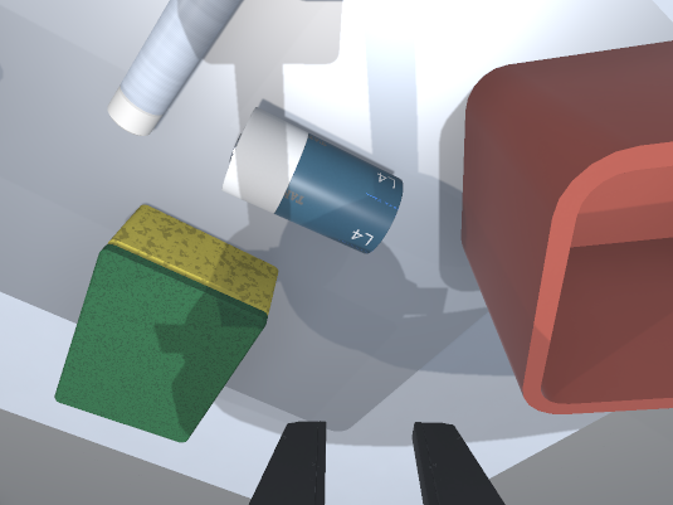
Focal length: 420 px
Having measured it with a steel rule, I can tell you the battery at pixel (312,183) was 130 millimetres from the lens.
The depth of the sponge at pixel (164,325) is 154 millimetres.
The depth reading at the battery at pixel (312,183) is 130 millimetres.
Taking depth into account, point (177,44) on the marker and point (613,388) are 154 millimetres apart.
